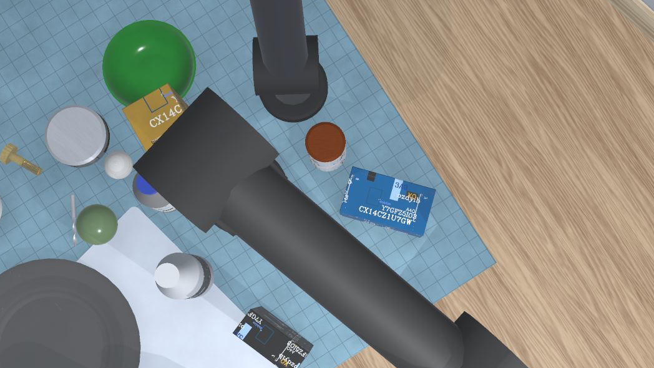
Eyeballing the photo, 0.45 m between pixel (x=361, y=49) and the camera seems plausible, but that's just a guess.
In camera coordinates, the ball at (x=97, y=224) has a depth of 1.6 m.
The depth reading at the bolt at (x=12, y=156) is 1.65 m.
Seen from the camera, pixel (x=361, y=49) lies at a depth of 2.35 m.
